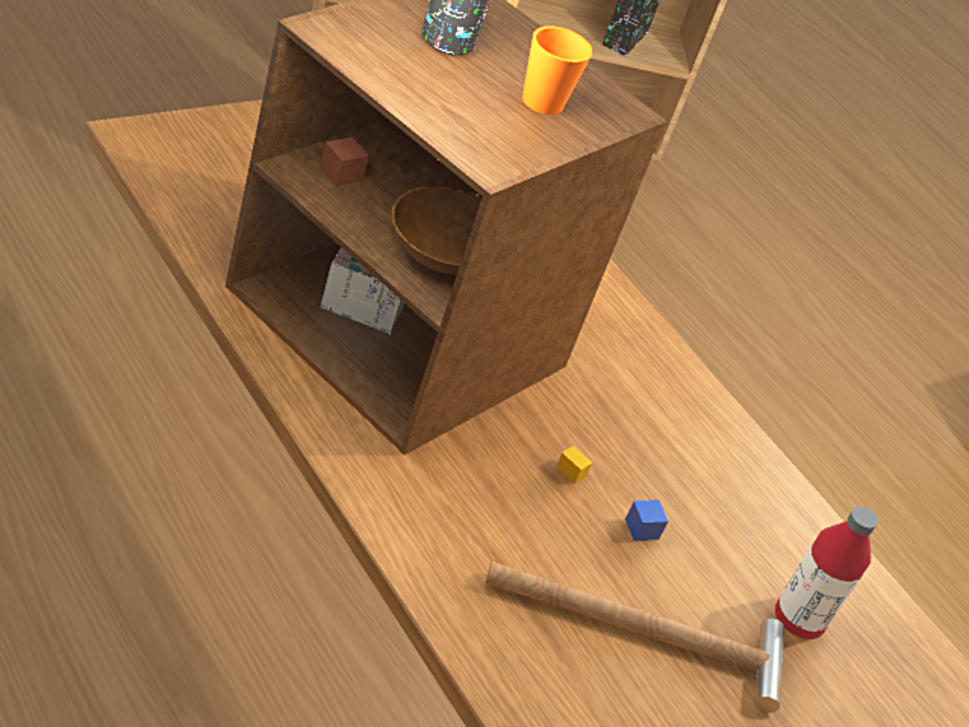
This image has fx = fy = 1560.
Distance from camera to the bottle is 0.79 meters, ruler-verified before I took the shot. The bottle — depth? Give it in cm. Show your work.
Depth = 79.0 cm (your figure)
Answer: 79.0 cm
